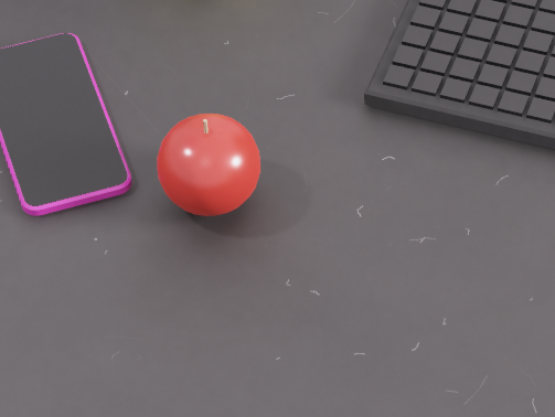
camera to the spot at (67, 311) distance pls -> Approximately 1.54 m
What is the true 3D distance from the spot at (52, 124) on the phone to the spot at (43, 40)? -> Approximately 0.08 m
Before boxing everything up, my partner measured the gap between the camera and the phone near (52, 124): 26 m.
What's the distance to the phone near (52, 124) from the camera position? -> That 26 m doesn't fit this picture. I'd estimate 1.63 m.
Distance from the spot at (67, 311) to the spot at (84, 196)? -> Approximately 0.09 m
